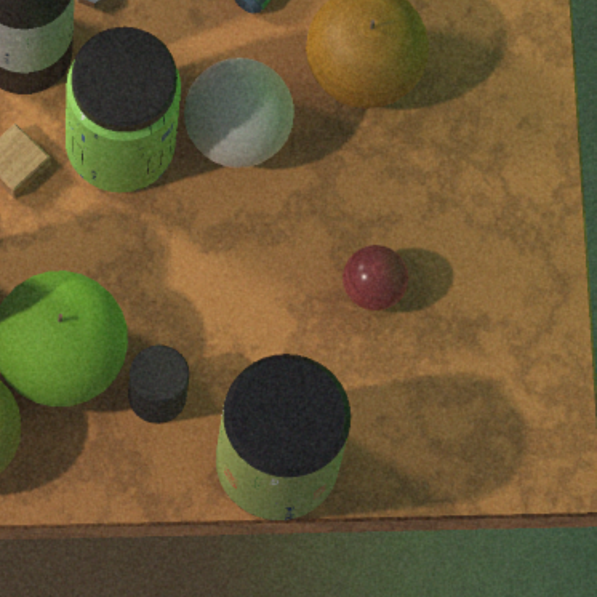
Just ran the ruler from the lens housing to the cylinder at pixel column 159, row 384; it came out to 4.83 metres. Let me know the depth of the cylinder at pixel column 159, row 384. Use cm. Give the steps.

Distance from the camera ≈ 483.0 cm (your figure)
No estimate is needed, so the answer is 483.0 cm.
